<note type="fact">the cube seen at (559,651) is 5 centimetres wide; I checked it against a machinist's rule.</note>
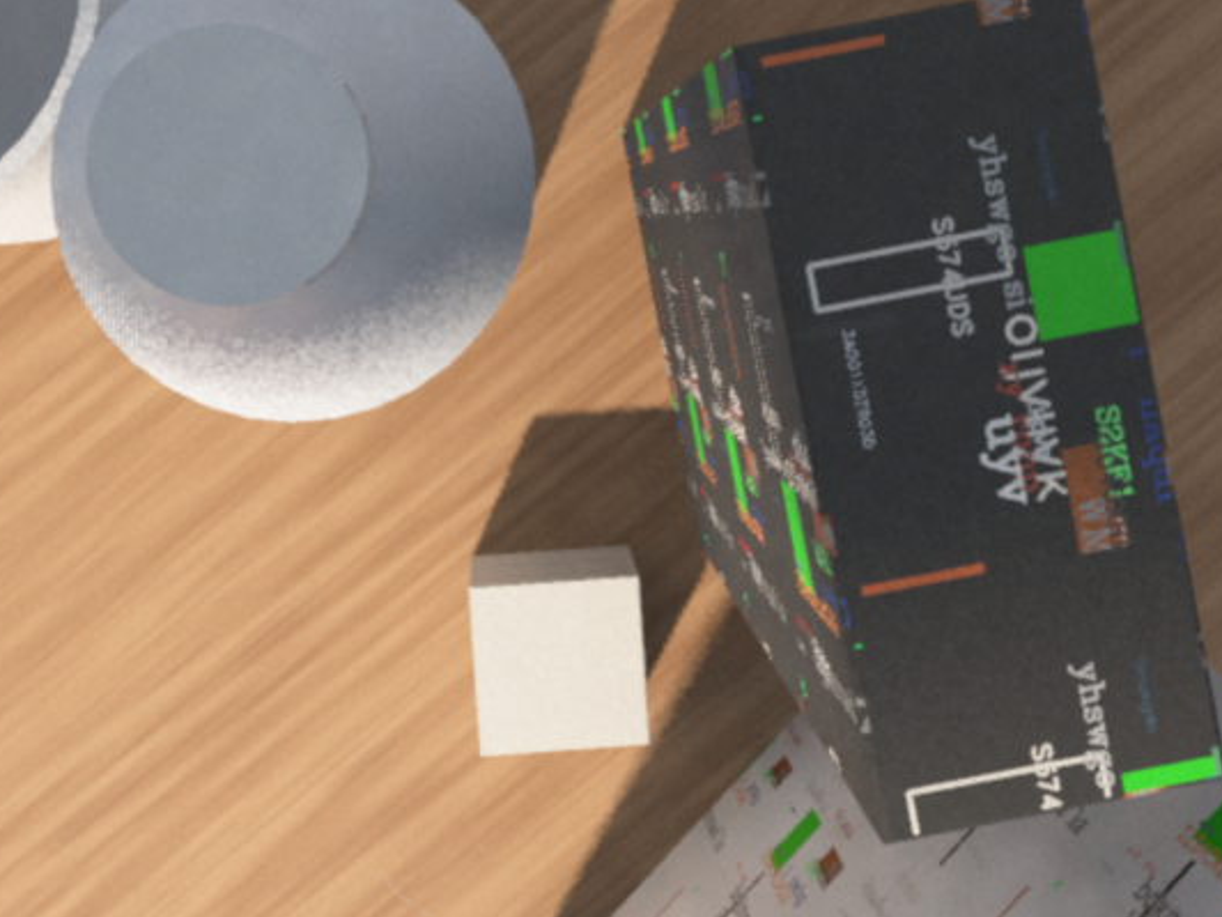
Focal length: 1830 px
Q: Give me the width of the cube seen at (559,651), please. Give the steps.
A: Physical size = 5.0 cm (given)
There's nothing to calculate: the width is 5.0 cm.
